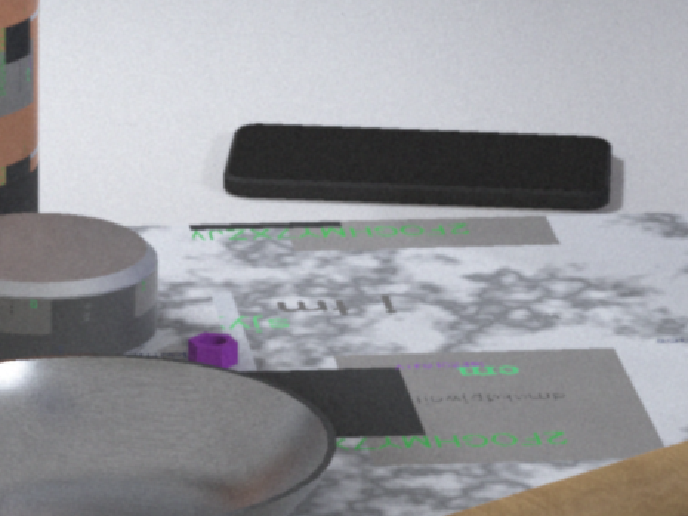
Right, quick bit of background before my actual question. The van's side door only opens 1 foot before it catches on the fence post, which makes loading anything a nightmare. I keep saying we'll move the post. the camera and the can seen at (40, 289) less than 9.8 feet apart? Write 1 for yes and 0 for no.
1
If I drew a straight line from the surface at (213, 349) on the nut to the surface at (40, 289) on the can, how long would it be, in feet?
0.2 feet
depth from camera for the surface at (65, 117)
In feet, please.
7.2 feet
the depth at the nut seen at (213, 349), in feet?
6.2 feet
